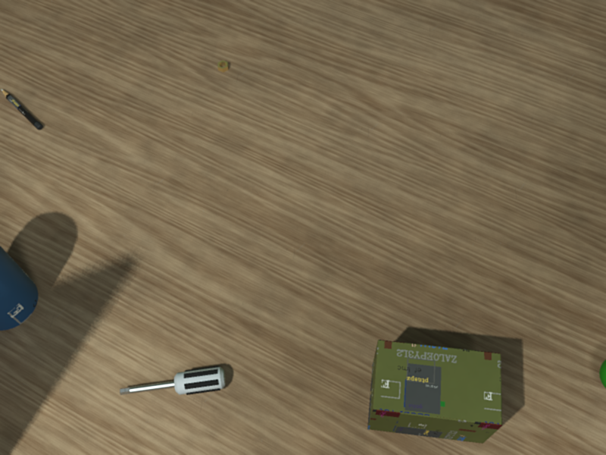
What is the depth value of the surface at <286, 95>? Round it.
0.82 meters
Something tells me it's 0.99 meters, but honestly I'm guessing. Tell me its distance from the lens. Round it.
0.82 meters
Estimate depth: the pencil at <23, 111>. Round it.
0.81 meters
